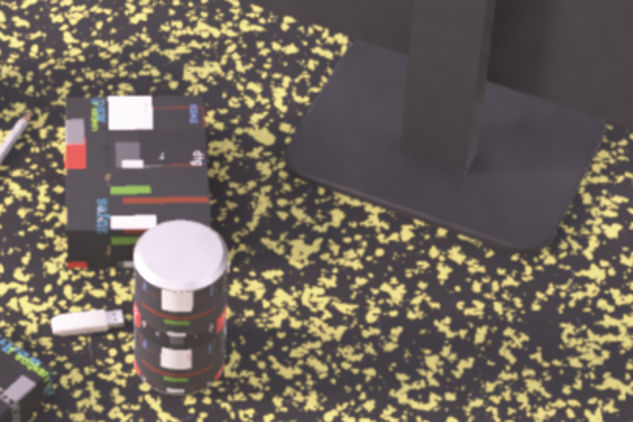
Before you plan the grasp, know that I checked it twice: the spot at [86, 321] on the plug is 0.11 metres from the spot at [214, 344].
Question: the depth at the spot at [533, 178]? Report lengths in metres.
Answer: Approximately 2.14 metres.

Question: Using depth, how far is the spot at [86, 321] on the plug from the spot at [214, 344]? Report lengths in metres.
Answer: 0.11 metres.

